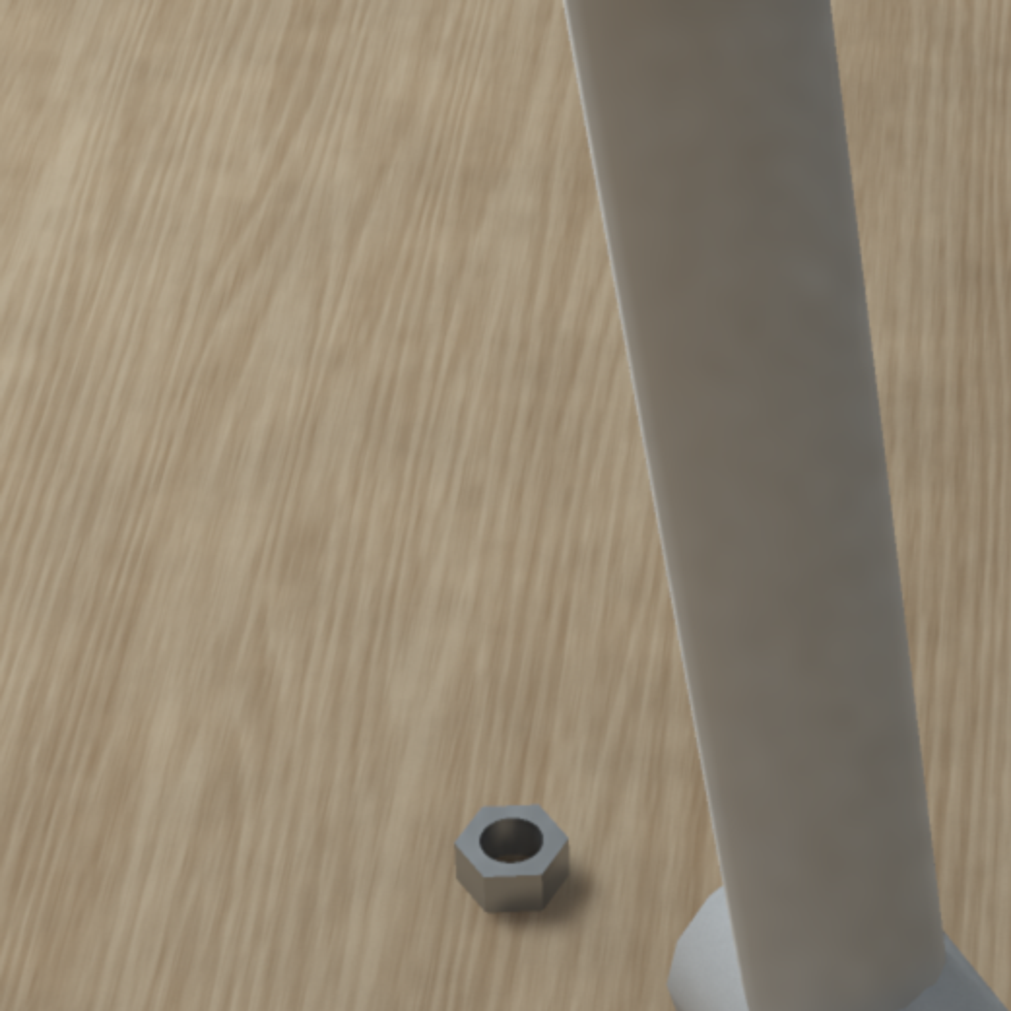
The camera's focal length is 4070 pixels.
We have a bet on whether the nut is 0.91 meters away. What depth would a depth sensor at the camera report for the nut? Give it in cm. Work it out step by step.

Physical size ≈ 3.6 cm
Endpoints: (456, 858), (567, 858)
Apparent size = 567 - 456 = 111 px
Distance = focal length × physical size / apparent size = 4070 × 3.6 / 111 = 132.0 cm
